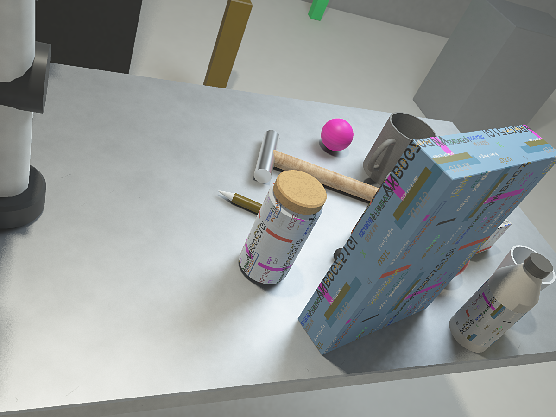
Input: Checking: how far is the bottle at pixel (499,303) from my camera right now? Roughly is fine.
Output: 26in
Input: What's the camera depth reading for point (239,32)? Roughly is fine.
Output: 82in
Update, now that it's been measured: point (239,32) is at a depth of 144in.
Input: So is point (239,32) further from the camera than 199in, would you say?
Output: Nope
